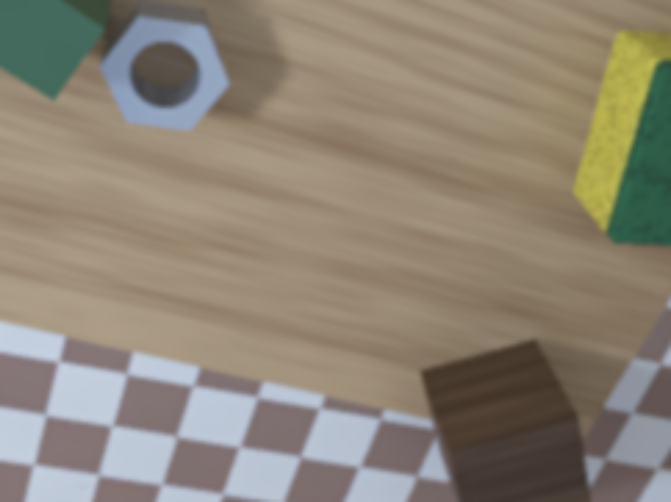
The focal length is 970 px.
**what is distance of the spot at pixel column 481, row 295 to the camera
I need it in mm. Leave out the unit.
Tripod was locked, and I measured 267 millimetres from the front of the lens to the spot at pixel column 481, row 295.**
267

